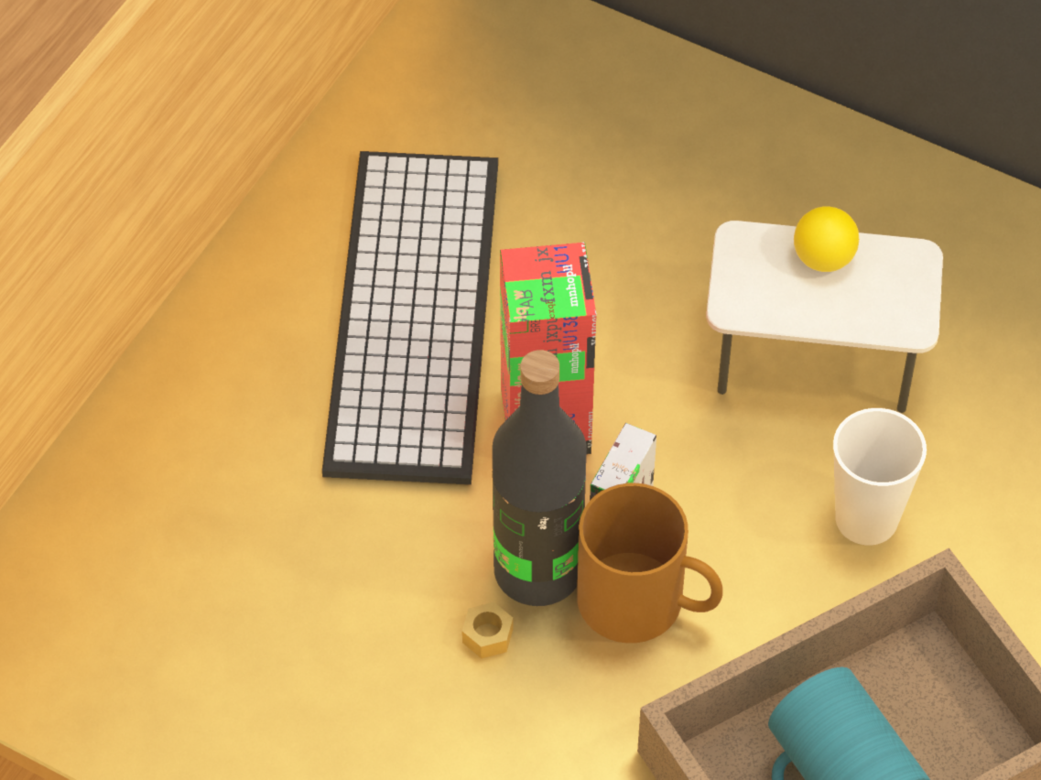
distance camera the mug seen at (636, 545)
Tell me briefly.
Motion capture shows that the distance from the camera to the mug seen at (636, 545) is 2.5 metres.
The z-distance from the camera to the mug seen at (636, 545) is 2.5 metres.
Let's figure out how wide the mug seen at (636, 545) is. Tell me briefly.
Measured across, the mug seen at (636, 545) comes to 0.1 metres.
